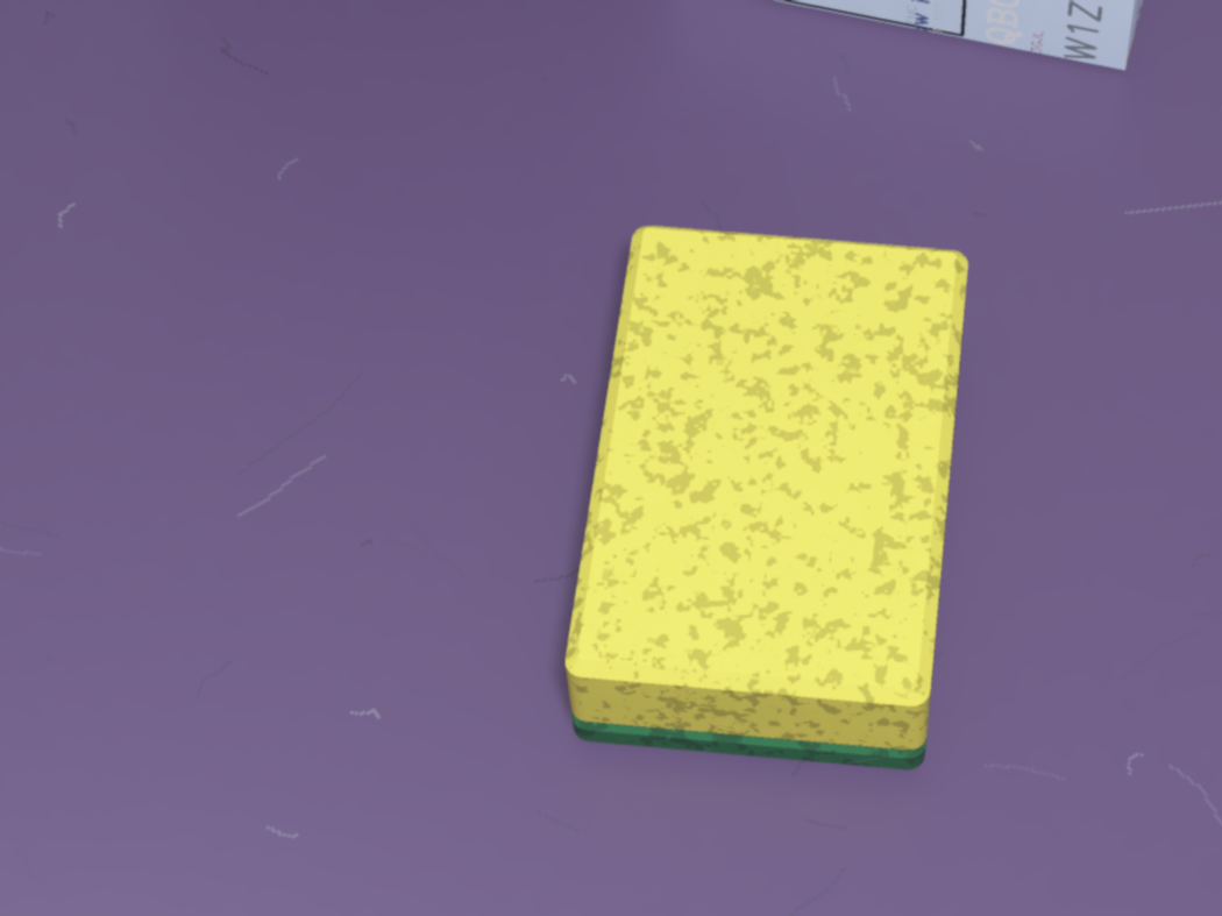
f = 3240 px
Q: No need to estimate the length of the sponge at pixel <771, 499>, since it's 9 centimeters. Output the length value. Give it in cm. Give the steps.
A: Physical span ≈ 9.0 cm (your figure)
Answer: 9.0 cm
